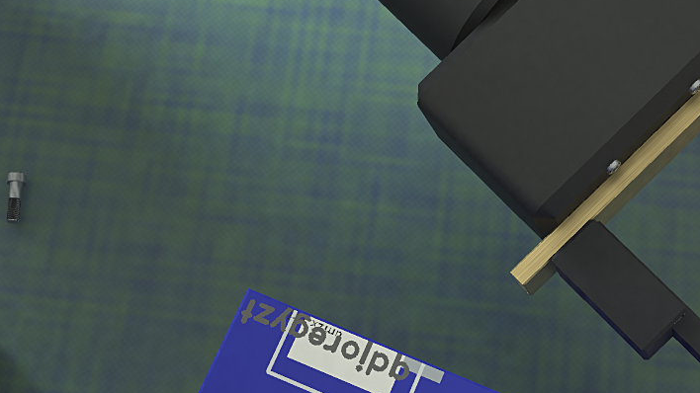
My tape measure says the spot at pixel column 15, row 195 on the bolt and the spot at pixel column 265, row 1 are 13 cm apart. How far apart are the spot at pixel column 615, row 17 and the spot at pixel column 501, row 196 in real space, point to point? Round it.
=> 7 cm.
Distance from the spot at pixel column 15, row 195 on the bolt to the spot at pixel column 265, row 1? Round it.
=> 13 cm.
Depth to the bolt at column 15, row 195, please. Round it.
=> 57 cm.
